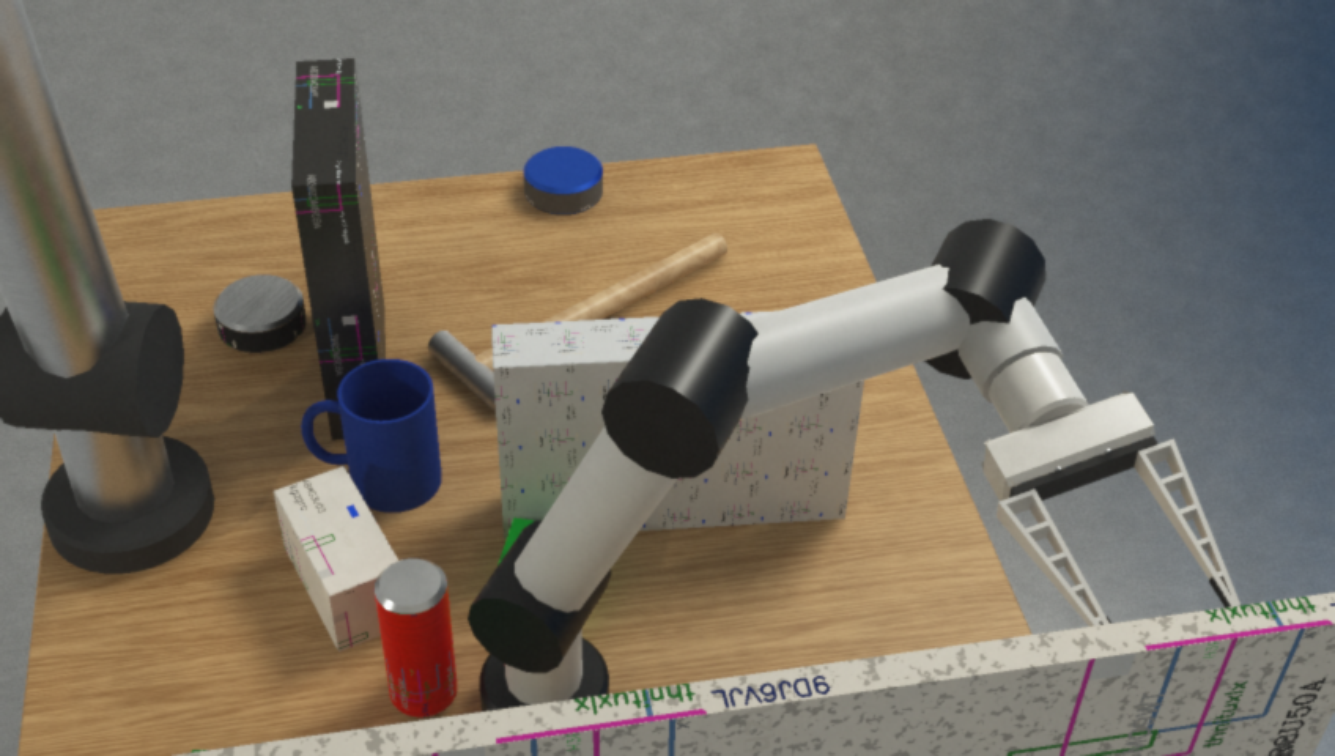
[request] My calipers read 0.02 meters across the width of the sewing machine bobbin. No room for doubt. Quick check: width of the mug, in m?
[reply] 0.12
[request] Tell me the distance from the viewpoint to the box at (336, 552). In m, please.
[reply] 1.33
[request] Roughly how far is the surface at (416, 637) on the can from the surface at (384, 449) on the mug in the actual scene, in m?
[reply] 0.22
